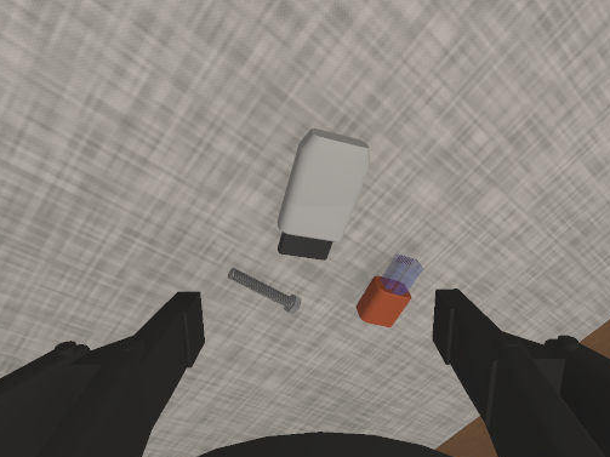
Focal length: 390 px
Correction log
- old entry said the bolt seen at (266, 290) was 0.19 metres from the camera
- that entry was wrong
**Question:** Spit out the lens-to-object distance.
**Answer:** About 0.166 metres.

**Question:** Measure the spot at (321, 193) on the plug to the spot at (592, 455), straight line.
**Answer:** About 0.101 metres.

